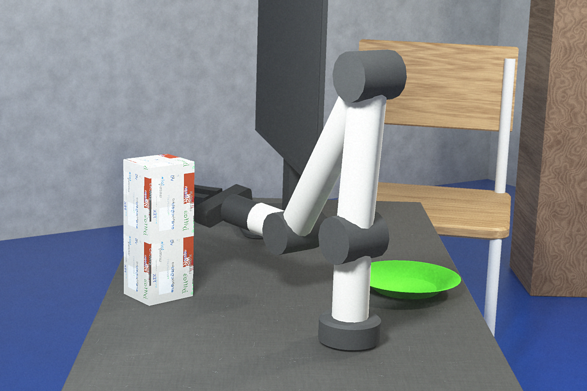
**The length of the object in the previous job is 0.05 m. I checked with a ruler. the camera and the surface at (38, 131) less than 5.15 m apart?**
yes

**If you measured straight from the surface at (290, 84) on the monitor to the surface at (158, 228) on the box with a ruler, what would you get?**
approx. 0.48 m

